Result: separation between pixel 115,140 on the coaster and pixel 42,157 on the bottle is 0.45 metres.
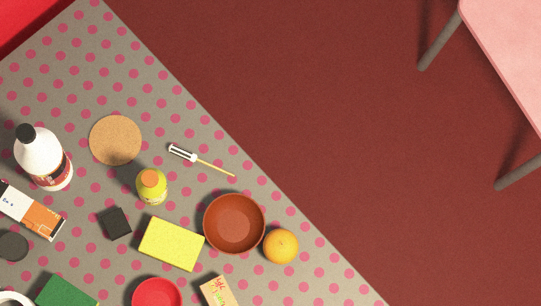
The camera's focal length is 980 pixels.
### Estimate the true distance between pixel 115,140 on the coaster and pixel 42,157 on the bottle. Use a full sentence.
Pixel 115,140 on the coaster and pixel 42,157 on the bottle are 0.45 metres apart.

